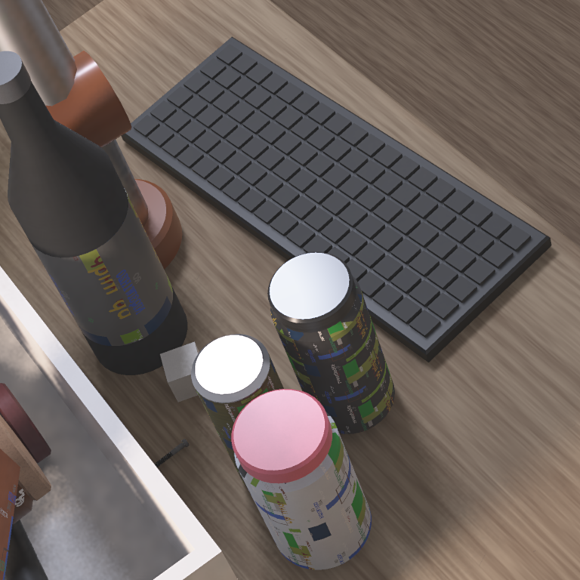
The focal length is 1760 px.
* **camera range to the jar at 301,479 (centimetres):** 110
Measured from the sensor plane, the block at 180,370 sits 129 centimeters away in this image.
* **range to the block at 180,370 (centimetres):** 129
